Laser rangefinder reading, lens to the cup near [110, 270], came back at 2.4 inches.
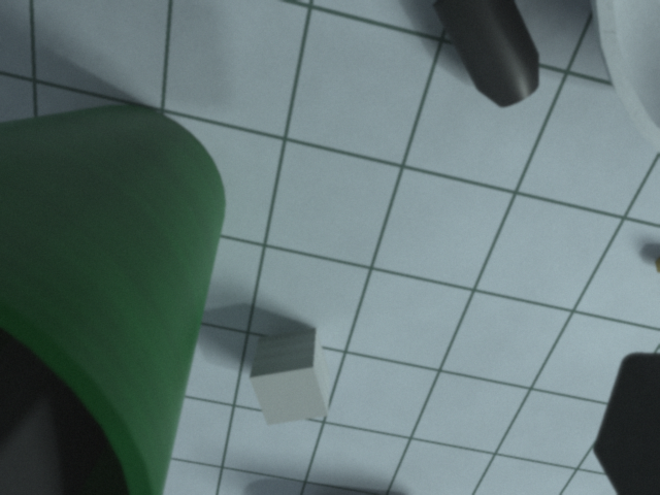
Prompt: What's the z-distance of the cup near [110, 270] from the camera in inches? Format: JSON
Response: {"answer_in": 2.4}

